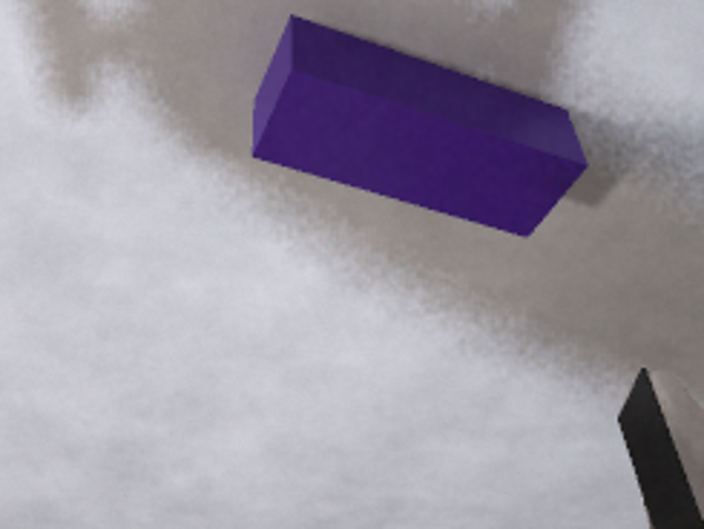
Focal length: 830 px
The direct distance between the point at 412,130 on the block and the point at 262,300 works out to 11.8 centimeters.
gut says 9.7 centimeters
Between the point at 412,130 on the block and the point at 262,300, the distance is 11.8 centimeters.
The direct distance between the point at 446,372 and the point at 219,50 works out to 18.8 centimeters.
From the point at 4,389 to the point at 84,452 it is 6.2 centimeters.
